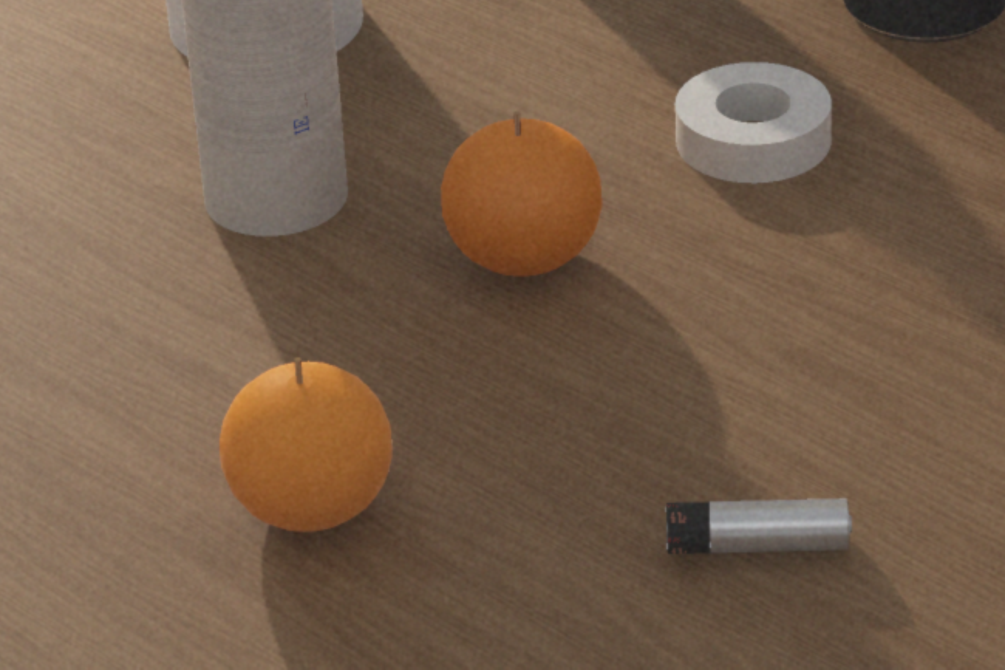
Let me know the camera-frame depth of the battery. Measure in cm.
123 cm

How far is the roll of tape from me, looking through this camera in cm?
144 cm

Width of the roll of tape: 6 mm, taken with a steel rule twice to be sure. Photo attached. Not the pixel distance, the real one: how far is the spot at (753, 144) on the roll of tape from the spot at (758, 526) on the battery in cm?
25 cm

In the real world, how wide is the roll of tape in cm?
6 mm can't be right. It looks like about 6 cm.

